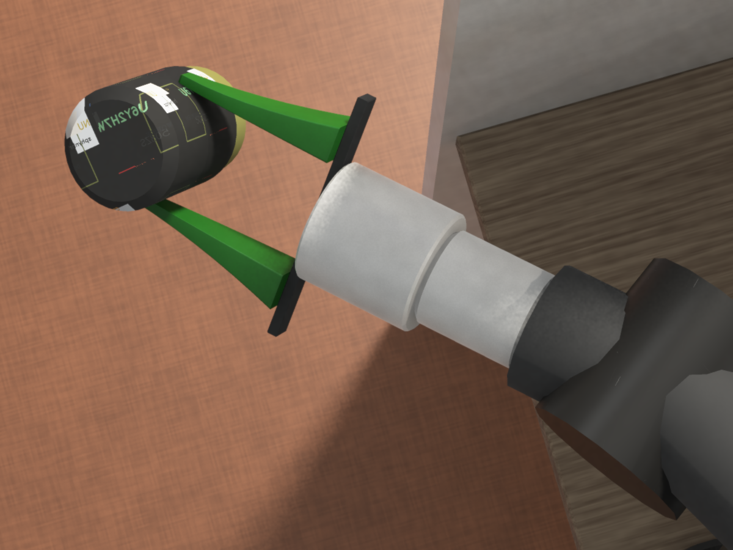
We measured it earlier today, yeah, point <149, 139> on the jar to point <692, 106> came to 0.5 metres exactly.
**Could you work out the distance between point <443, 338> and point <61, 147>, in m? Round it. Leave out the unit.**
0.5

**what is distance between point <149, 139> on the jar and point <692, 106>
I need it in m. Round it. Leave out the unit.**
0.5

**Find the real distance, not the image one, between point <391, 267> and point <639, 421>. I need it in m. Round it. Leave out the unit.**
0.2

